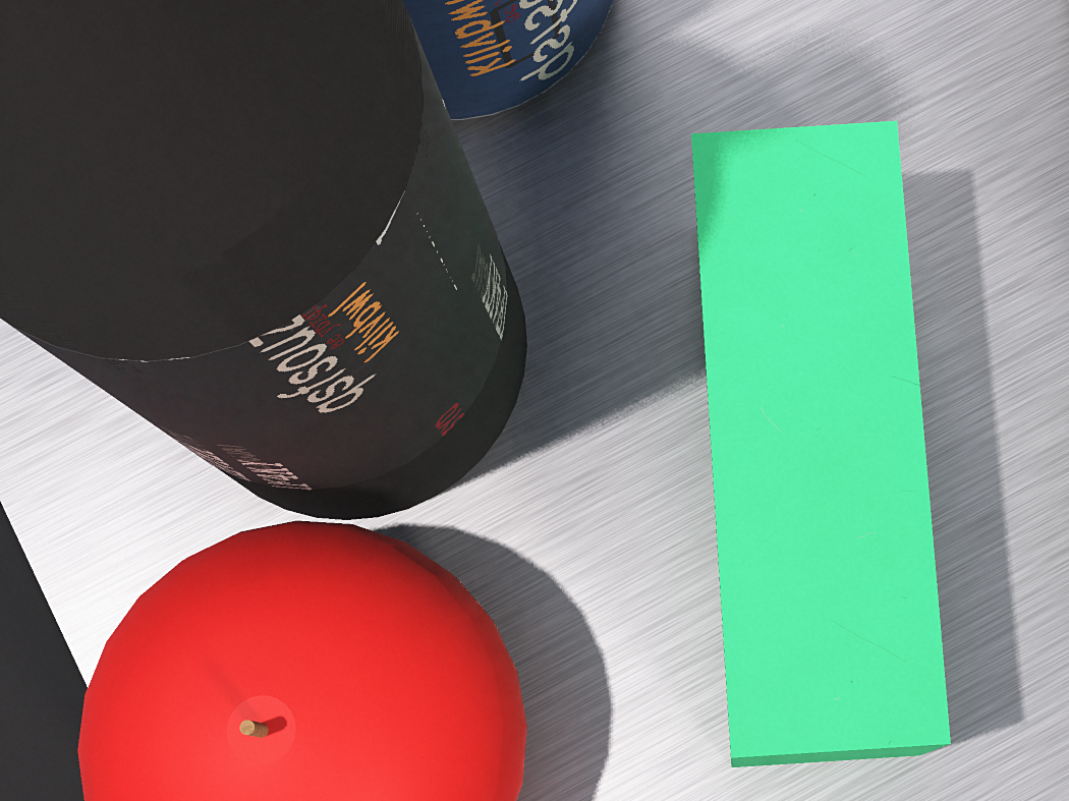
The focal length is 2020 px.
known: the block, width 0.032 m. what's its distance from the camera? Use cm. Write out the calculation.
Real size = 3.2 cm (your figure)
Endpoints: (712, 450), (923, 437)
Apparent size = √((923 - 712)² + (450 - 437)²) = 211 px
Distance from the camera = focal length · real size / apparent size = 2020 · 3.2 / 211 = 30.6 cm
